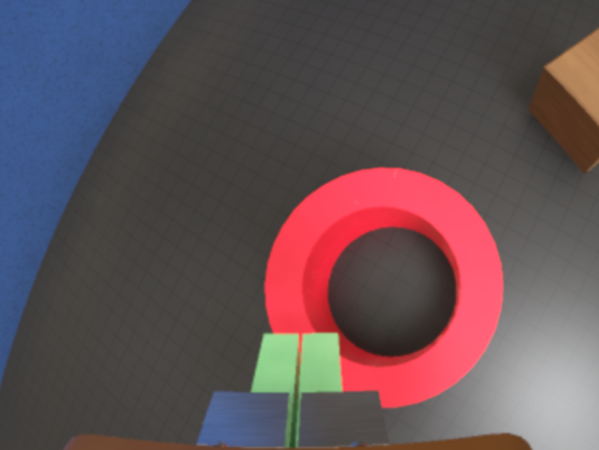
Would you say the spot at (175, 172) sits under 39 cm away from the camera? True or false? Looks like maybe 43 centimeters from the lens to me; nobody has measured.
True

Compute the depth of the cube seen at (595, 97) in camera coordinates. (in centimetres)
17.1 cm

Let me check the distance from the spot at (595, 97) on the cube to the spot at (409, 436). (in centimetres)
21.1 cm

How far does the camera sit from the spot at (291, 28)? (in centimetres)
30 cm

